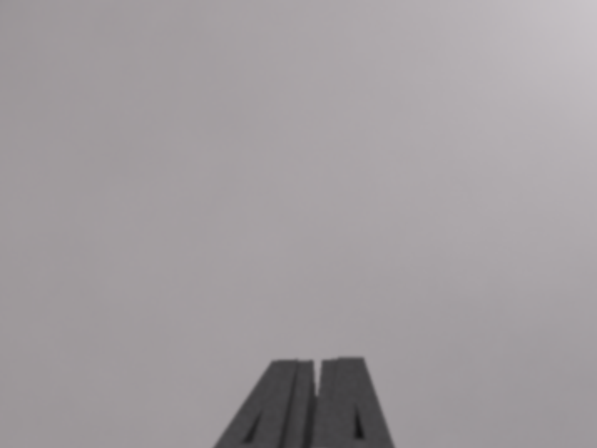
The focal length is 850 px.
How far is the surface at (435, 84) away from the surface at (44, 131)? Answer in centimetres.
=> 10.5
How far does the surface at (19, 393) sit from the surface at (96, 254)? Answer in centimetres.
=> 4.2
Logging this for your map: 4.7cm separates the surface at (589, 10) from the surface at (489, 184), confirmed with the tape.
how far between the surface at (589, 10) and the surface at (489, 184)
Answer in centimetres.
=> 4.7
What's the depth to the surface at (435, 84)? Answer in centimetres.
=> 20.4
